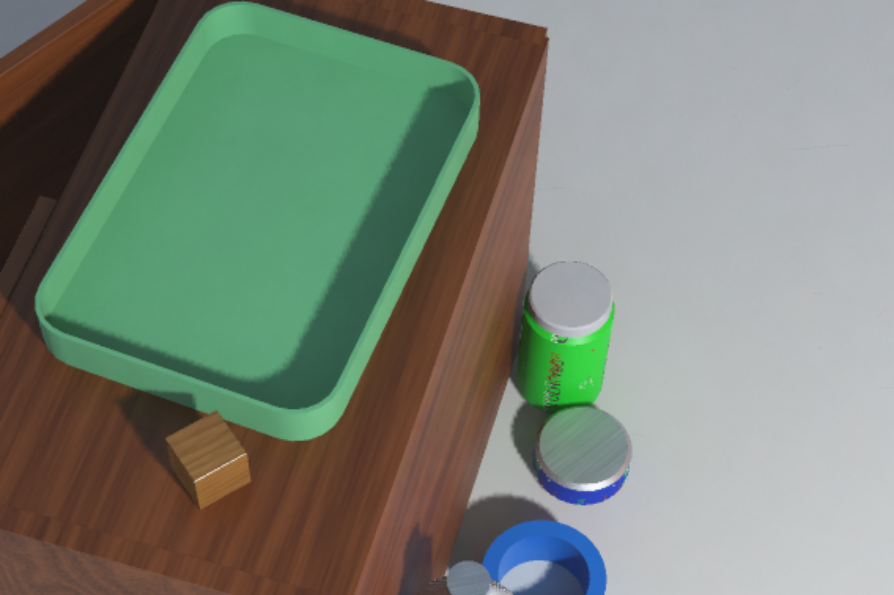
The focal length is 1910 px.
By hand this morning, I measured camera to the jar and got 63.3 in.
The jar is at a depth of 63.3 in.
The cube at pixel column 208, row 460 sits 46.2 in from the camera.
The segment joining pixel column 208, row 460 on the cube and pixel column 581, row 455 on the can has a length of 21.9 in.
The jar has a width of 2.9 in.
